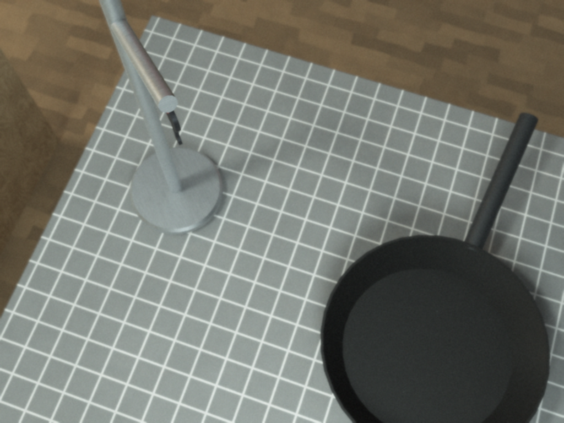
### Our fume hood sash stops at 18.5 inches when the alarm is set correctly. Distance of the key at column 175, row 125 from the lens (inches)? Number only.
19.1

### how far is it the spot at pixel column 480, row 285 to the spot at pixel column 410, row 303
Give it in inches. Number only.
3.2

